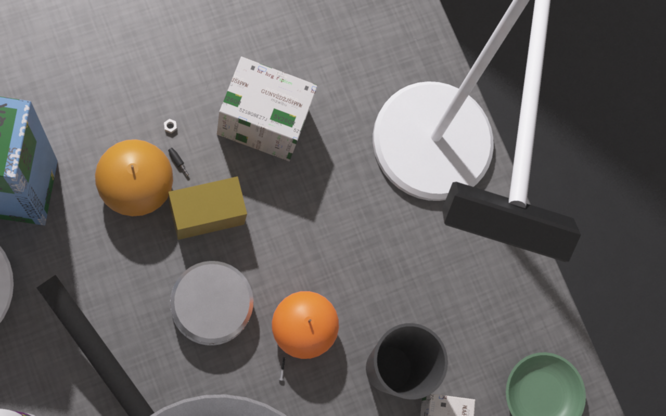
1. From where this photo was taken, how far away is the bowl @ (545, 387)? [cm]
109.6
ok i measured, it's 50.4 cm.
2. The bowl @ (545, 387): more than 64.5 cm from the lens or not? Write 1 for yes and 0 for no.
0
